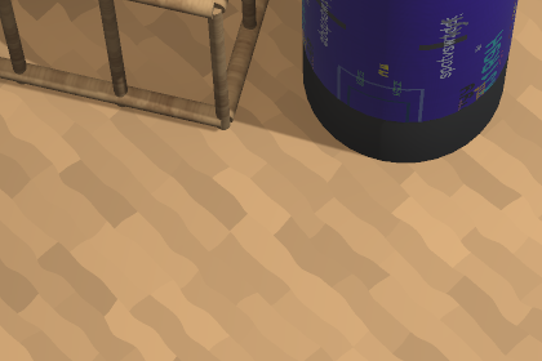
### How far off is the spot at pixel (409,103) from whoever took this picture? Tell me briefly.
95.3 cm from the camera.

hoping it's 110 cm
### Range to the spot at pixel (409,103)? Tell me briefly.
About 95.3 cm.

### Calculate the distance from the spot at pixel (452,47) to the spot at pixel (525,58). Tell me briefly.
It comes to 11.9 cm.

